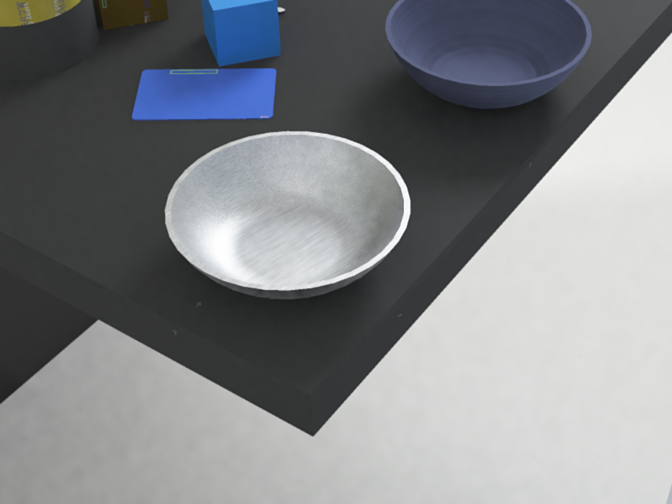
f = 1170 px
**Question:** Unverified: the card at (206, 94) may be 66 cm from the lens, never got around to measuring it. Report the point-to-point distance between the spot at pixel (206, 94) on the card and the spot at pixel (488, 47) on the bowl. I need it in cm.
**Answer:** 19 cm

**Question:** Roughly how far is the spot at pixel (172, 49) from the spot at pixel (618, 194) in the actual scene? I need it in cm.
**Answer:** 143 cm

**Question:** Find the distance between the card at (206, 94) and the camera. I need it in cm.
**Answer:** 73 cm

